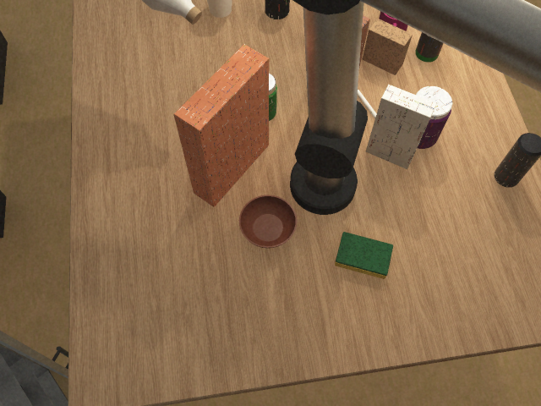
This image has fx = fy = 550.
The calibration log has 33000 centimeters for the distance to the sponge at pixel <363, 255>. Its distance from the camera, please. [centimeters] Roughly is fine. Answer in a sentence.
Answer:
That 33000 centimeters doesn't fit this picture. I'd estimate 108 centimeters.
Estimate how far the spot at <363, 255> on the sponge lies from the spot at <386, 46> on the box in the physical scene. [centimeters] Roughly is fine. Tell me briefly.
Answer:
roughly 49 centimeters
